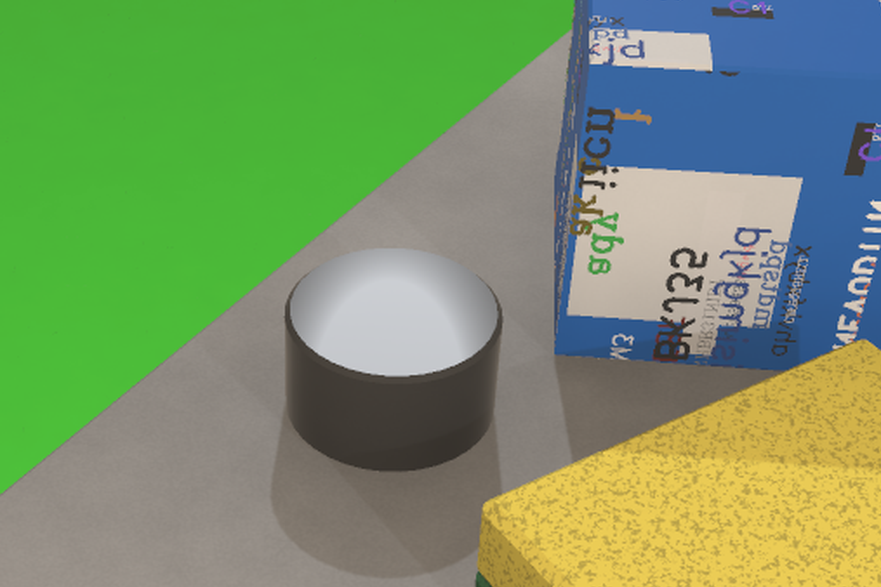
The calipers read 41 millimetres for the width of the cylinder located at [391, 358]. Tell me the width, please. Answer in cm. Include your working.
Actual span ≈ 4.1 cm (given)
There's nothing to calculate: the width is 4.1 cm.
